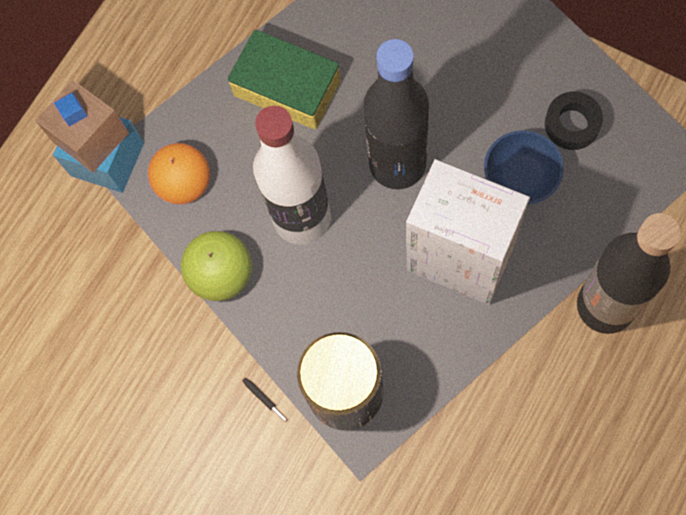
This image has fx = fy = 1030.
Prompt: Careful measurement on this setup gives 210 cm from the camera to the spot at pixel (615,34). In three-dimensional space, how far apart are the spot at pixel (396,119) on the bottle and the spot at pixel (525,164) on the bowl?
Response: It comes to 19.8 cm.

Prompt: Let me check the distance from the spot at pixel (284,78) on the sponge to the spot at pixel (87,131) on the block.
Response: It comes to 20.5 cm.

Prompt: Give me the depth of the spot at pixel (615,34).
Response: The depth is 210 cm.

